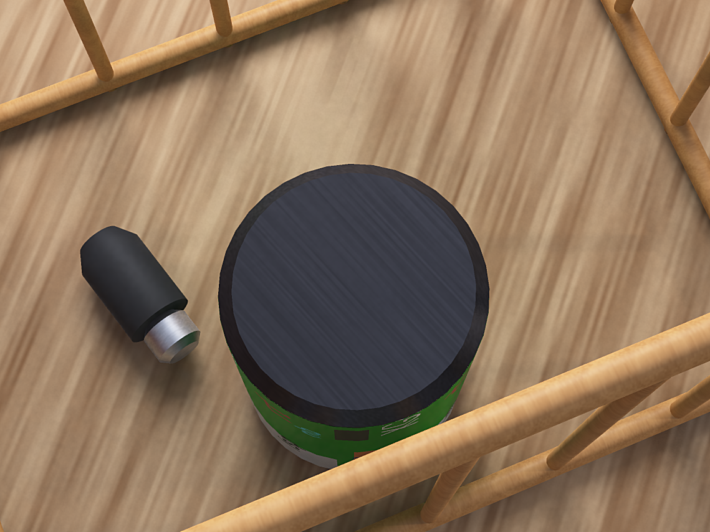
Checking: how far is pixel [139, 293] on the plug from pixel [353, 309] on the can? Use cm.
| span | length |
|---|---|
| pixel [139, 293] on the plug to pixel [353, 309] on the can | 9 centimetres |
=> 9 centimetres
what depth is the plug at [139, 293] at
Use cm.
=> about 37 centimetres
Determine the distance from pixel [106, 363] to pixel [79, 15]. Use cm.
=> about 9 centimetres
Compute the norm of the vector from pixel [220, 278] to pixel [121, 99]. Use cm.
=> about 12 centimetres
